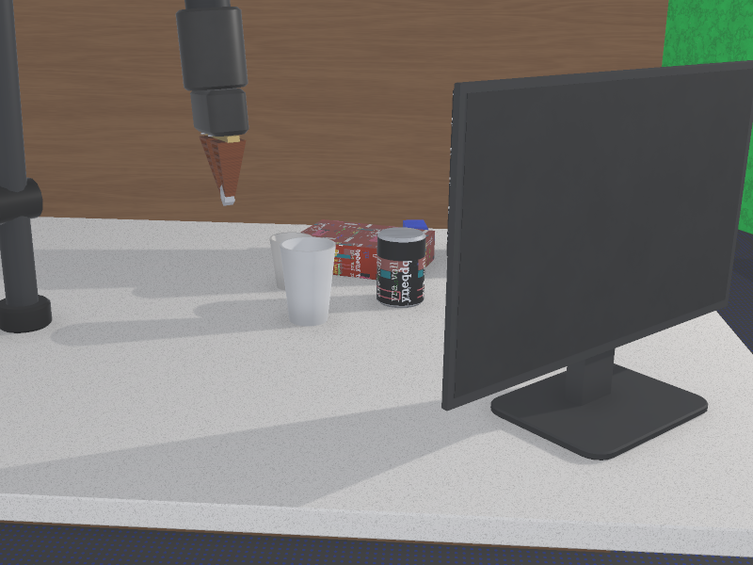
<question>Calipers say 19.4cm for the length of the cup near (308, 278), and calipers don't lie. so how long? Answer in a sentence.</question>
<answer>The true length of the cup near (308, 278), not its pixel size, is 19.4cm.</answer>
